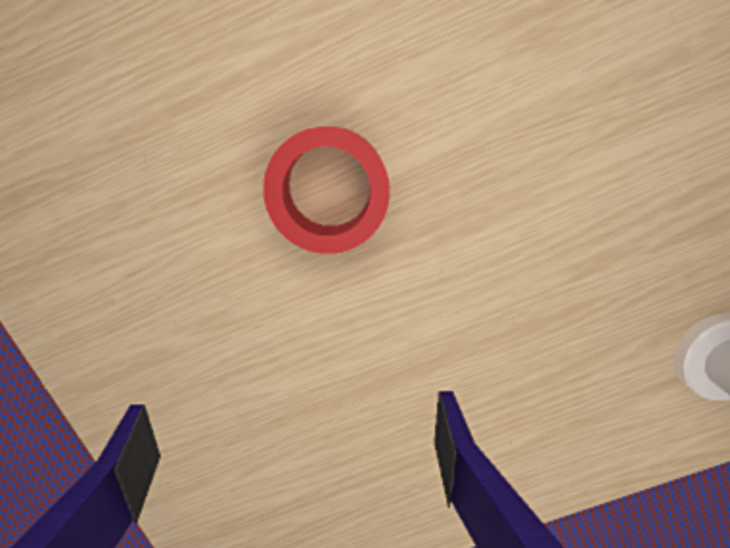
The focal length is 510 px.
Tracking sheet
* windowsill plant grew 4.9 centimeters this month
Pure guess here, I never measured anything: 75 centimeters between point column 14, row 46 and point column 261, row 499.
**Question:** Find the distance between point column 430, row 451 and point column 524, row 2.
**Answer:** approximately 45.1 centimeters

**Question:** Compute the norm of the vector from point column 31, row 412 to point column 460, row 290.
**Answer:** approximately 123.6 centimeters

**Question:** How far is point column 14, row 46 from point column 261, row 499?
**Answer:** approximately 51.3 centimeters

